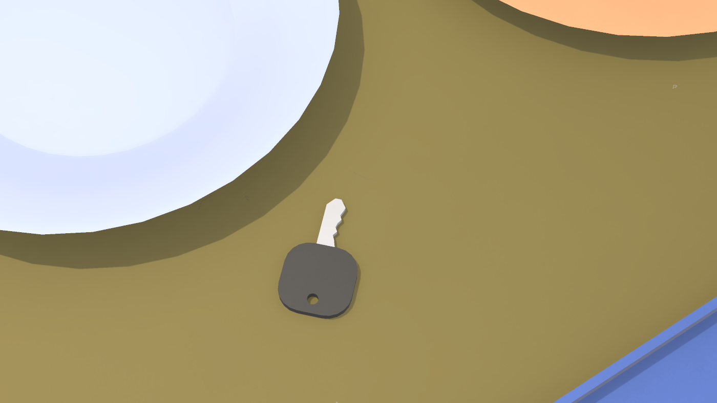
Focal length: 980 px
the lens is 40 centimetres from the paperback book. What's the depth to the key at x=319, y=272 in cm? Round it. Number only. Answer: 34
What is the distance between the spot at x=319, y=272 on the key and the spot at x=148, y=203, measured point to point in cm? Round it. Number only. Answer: 6
